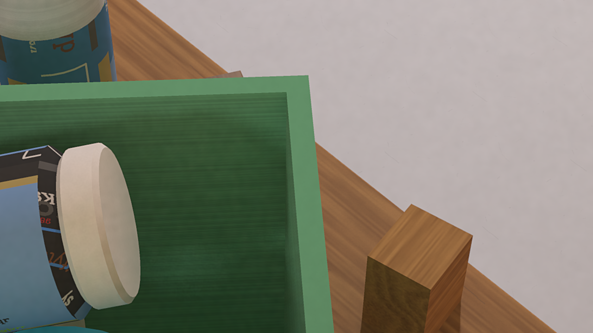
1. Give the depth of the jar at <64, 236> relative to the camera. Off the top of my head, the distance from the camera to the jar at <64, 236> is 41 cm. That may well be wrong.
It's 41.3 cm away.
